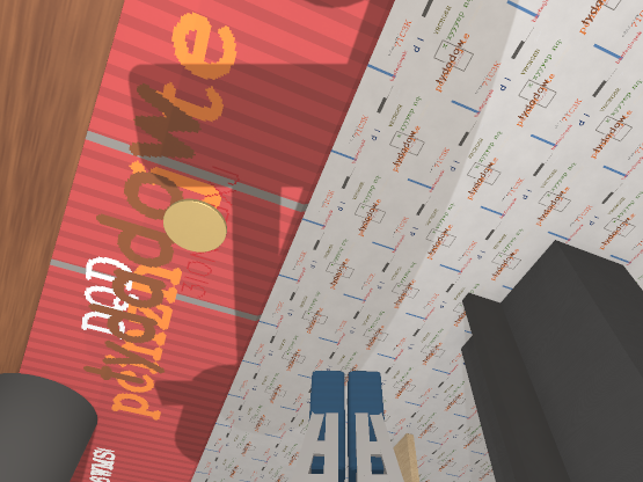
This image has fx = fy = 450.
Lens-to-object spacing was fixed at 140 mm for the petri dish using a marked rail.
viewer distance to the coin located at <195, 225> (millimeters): 184
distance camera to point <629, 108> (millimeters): 1067
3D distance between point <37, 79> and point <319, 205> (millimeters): 1123
